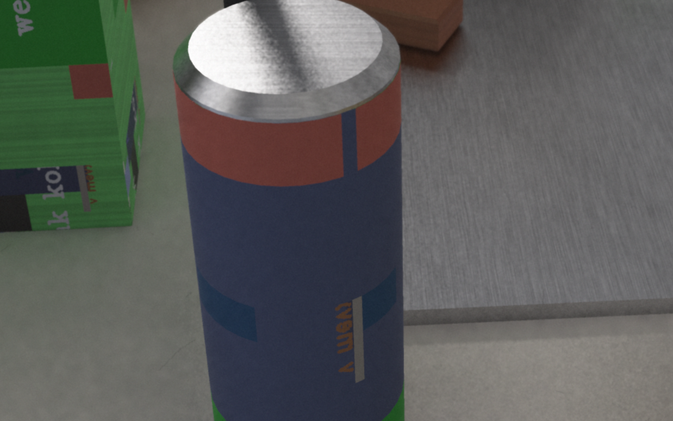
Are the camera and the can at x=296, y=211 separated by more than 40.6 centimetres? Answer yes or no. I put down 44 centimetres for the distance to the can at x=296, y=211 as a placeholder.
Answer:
No.
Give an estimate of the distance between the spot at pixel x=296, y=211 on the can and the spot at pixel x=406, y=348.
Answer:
Around 12.8 centimetres, point to point.
